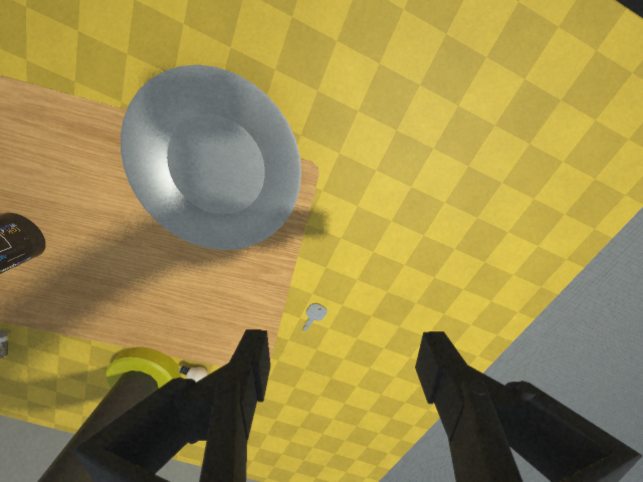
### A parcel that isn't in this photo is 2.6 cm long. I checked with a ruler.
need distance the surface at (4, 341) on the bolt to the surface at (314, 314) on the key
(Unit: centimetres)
~40.3 cm

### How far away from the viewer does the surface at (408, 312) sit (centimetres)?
~33.3 cm

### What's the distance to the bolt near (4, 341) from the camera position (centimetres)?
~35.1 cm

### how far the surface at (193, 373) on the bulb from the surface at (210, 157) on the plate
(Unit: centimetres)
~28.1 cm

